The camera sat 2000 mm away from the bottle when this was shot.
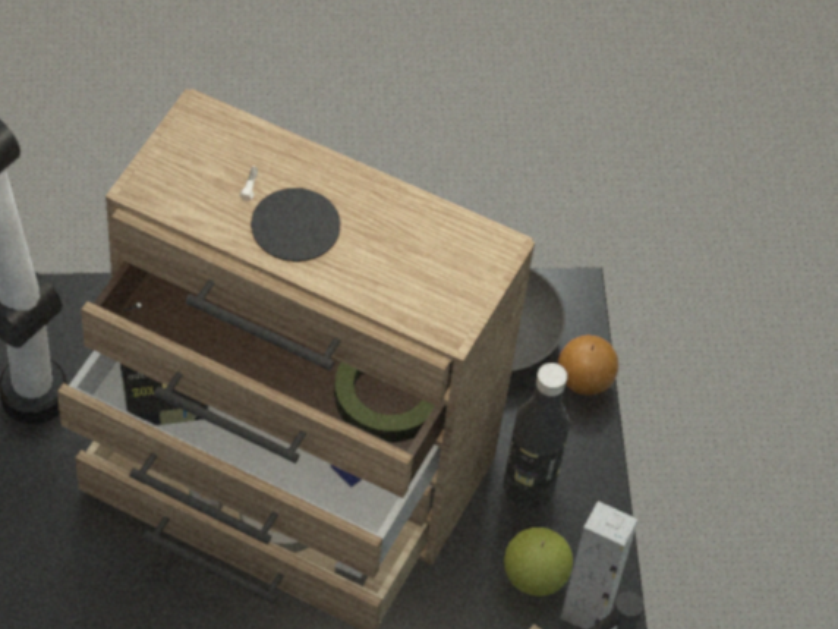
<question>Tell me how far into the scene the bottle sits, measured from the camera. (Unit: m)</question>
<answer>It's 2 m.</answer>
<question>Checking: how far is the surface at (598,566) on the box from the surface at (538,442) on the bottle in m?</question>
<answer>0.13 m</answer>
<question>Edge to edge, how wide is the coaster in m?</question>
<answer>0.07 m</answer>
